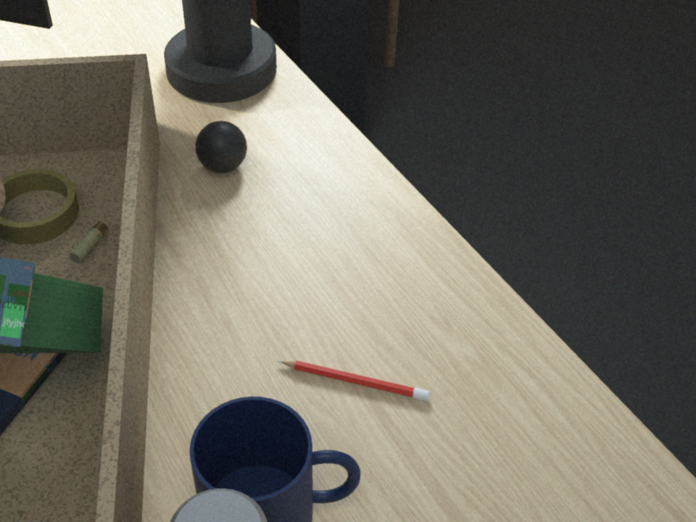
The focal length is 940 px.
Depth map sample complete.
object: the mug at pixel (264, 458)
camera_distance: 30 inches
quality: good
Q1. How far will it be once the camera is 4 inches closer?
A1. 26 inches

